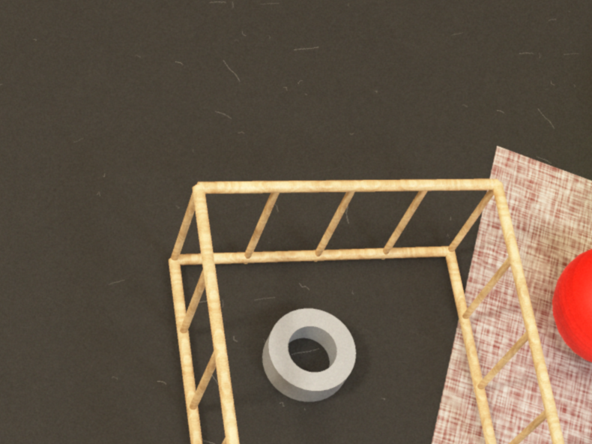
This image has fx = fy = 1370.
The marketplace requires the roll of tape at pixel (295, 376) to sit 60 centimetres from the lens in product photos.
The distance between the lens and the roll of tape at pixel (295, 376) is 85.7 centimetres.
